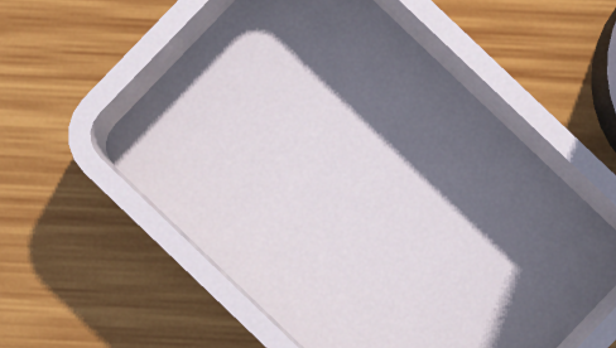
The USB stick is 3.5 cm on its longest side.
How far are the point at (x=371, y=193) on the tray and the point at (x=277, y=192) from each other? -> 2.9 cm
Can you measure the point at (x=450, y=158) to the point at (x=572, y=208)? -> 4.1 cm
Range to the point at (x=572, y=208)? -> 68.8 cm
